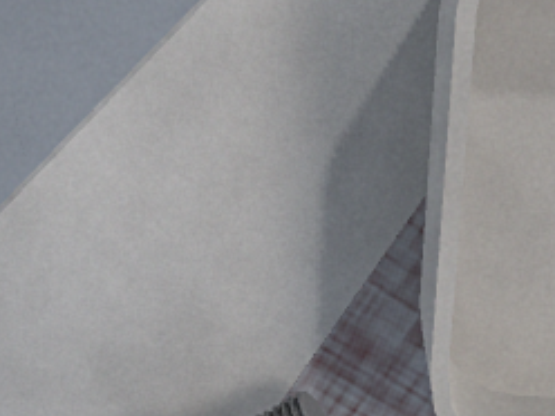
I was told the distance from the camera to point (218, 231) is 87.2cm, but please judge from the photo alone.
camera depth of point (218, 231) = 29.9cm
